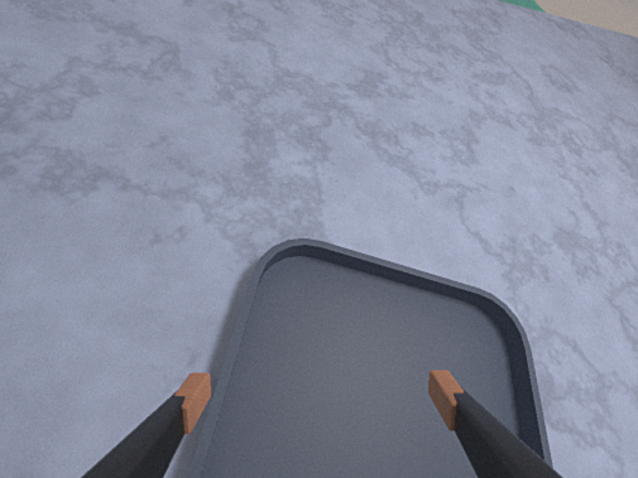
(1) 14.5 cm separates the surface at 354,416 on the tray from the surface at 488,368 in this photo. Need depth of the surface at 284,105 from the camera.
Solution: The depth is 43.1 cm.
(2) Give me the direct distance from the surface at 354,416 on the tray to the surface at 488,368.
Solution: The answer is 14.5 cm.
